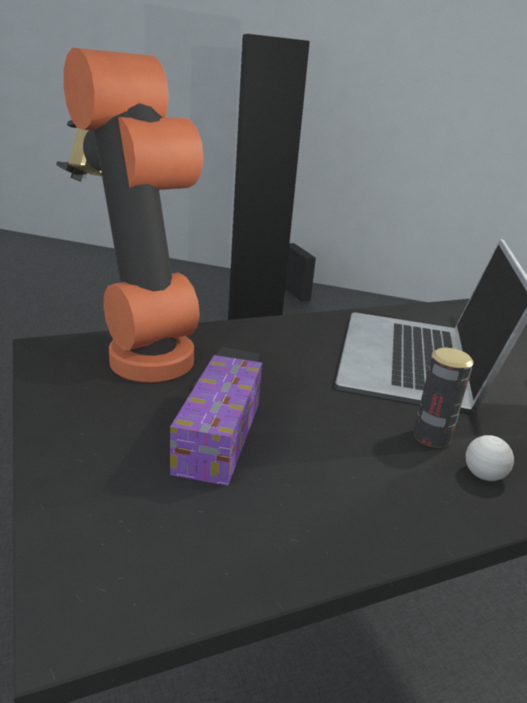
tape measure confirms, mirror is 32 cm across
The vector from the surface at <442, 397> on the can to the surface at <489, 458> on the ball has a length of 9.6 cm.
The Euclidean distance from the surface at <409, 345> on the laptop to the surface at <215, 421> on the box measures 50.9 cm.
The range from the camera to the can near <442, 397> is 72.6 cm.
